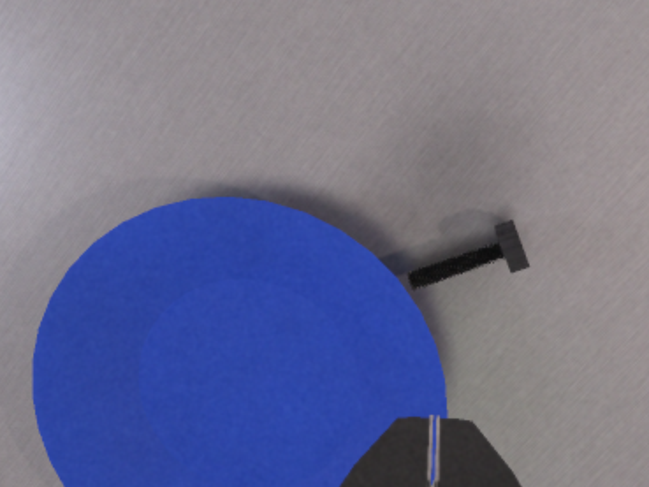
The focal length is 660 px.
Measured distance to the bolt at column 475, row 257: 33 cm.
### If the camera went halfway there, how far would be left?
Going by the figure you gave, it's 16.5 cm.

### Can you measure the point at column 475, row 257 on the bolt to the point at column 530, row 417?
The vector from the point at column 475, row 257 on the bolt to the point at column 530, row 417 has a length of 10.2 cm.

